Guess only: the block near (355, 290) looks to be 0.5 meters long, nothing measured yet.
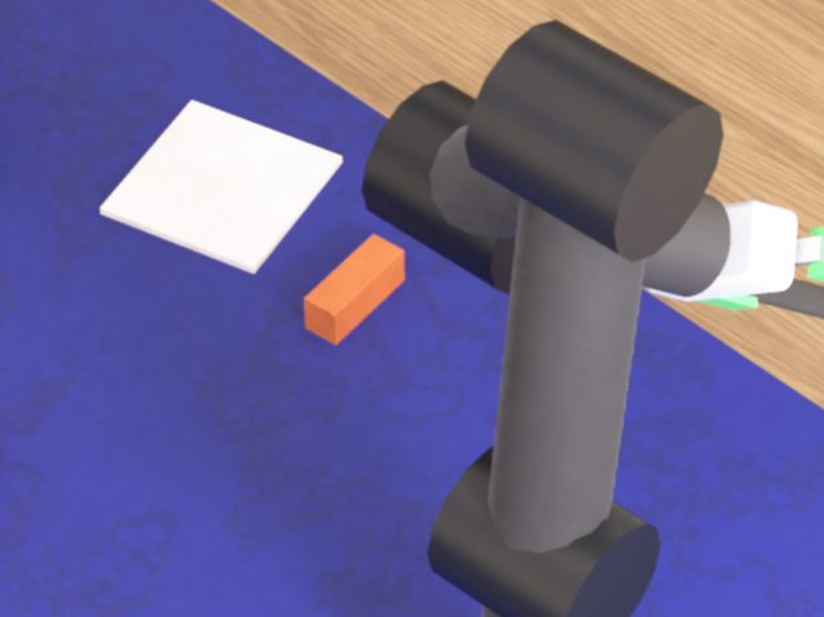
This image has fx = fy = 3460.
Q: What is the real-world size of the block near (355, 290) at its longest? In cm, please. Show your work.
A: Distance from the camera ≈ 199.8 cm
Edges: (311, 329), (399, 247)
Apparent span = √((399 − 311)² + (329 − 247)²) = 120 px
Physical span = distance from the camera × apparent span ÷ focal length = 199.8 × 120 ÷ 3460 = 6.9 cm
